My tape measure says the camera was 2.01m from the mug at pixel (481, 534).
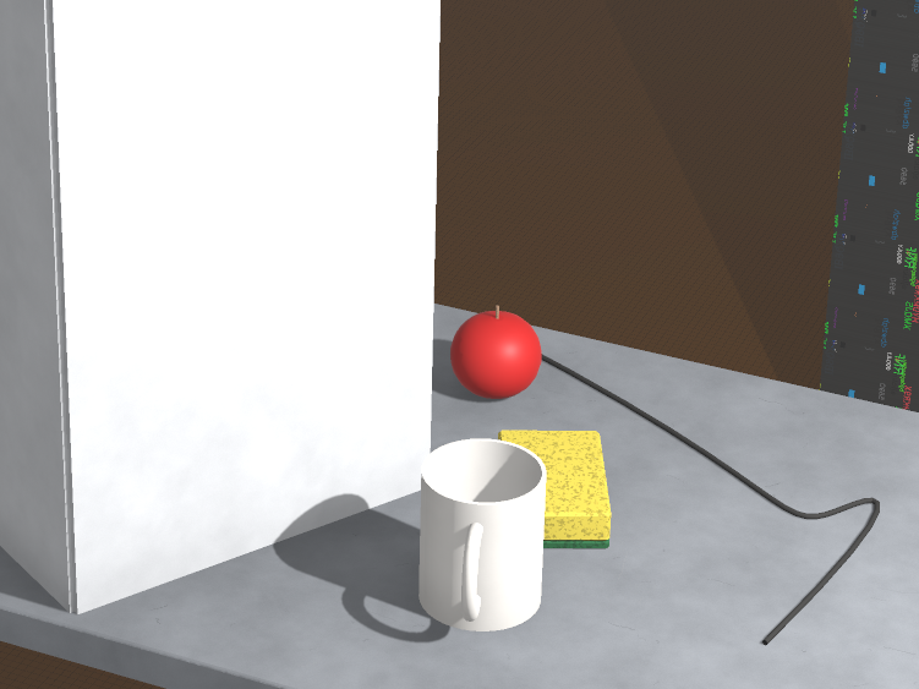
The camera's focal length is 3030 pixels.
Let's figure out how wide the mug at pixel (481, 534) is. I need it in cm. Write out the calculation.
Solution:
Distance from the camera ~ 201.0 cm, as given
Edges: (420, 533), (542, 536)
Apparent span = sqrt((542 - 420)**2 + (536 - 533)**2) = 122 px
Real span = distance from the camera * apparent span / focal length = 201.0 * 122 / 3030 = 8.1 cm
